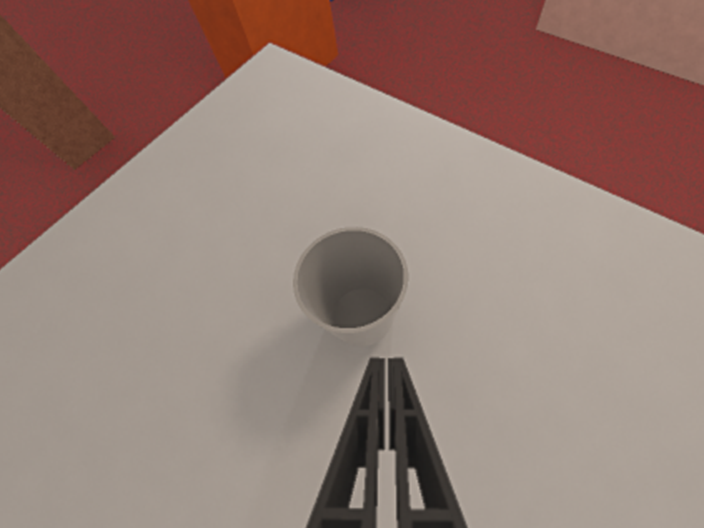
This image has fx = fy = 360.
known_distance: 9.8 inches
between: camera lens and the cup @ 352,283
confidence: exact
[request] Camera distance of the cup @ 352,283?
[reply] 9.8 inches.
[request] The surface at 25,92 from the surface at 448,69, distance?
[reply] Around 52.5 inches.
